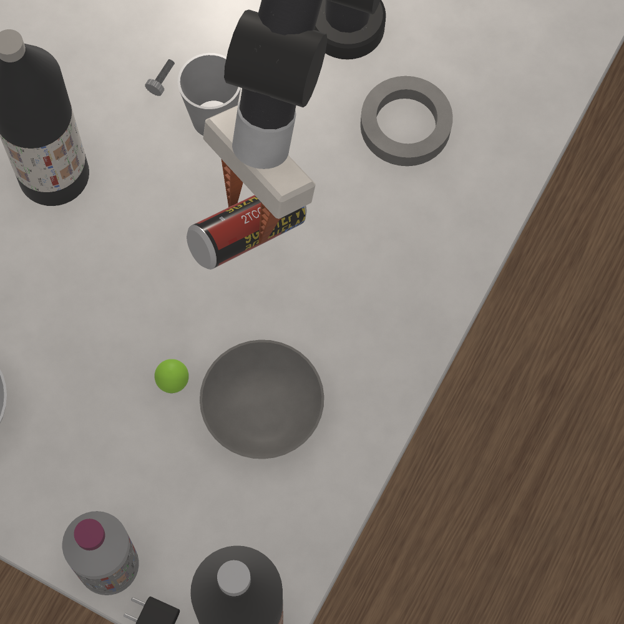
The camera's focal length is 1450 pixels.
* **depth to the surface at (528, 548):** 2.3 m
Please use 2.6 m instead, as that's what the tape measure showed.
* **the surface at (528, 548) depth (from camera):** 2.6 m
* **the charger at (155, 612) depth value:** 1.8 m
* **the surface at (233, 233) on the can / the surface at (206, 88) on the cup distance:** 0.3 m
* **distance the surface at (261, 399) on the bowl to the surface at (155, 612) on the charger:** 0.3 m
